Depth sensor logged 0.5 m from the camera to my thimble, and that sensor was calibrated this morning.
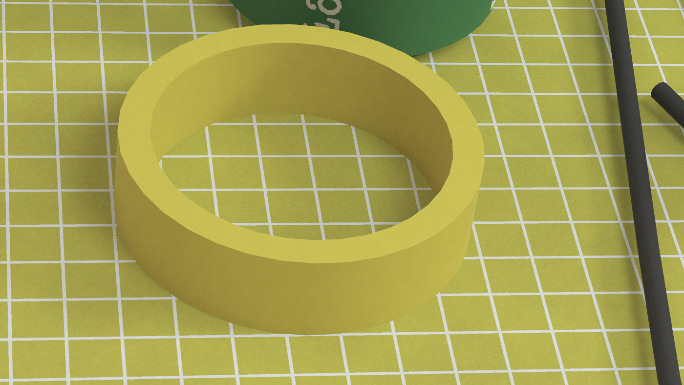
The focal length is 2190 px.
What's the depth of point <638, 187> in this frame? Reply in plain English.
Estimated at 0.572 m.
